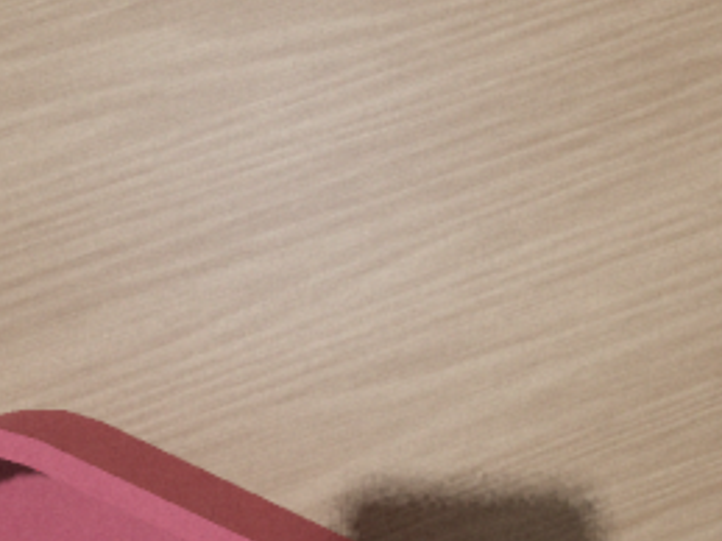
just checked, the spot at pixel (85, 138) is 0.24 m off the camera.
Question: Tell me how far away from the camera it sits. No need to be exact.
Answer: 0.24 m

